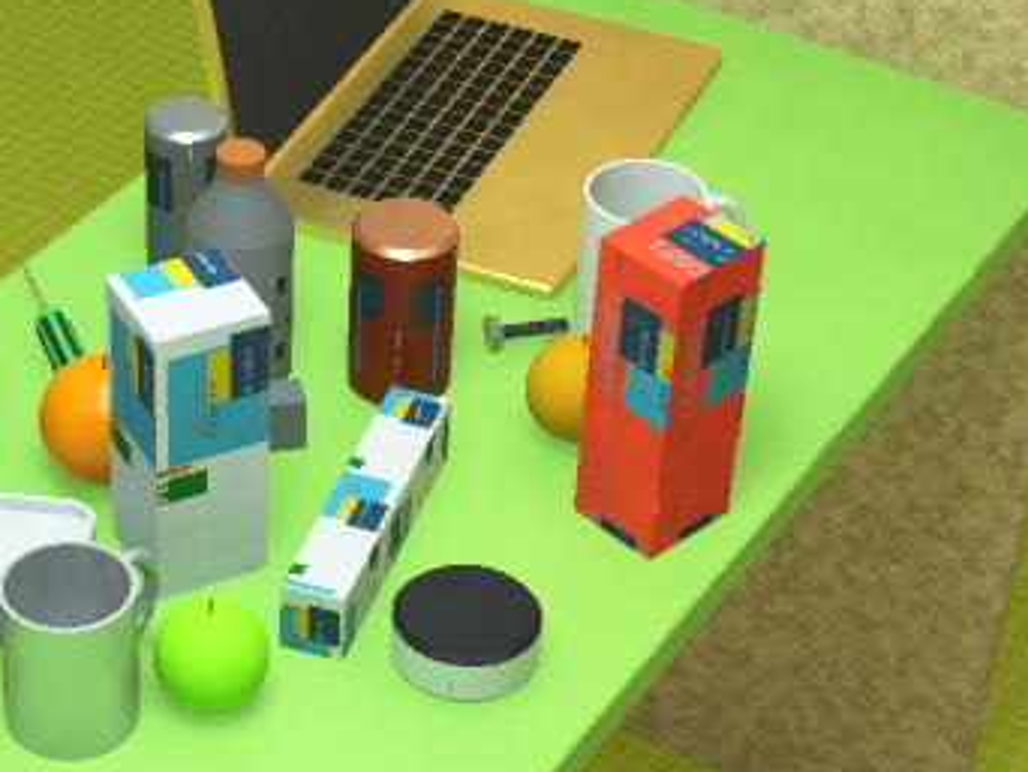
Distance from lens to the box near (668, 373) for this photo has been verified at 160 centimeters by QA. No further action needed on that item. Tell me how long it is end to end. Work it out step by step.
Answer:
Distance from the camera = 160.0 cm (as stated)
Endpoints: (639, 553), (689, 196)
Size in the image = sqrt((689 - 639)^2 + (553 - 196)^2) = 360 px
Focal length: about 2890 px
Actual size = distance from the camera * size in the image / focal length = 160.0 * 360 / 2890 = 19.9 cm
